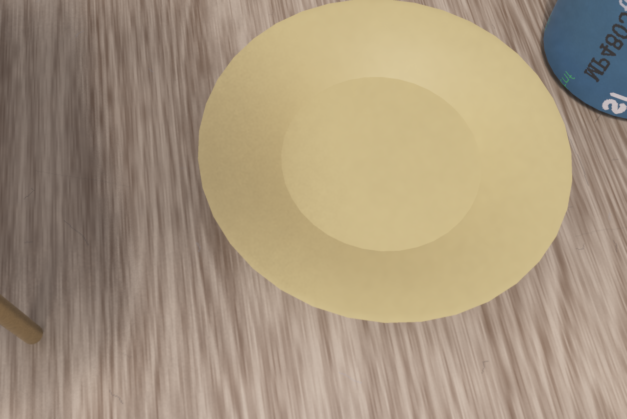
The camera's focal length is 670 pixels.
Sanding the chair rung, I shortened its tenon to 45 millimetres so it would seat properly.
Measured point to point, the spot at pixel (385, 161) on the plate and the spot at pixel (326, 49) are 61 millimetres apart.
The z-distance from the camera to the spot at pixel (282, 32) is 303 millimetres.
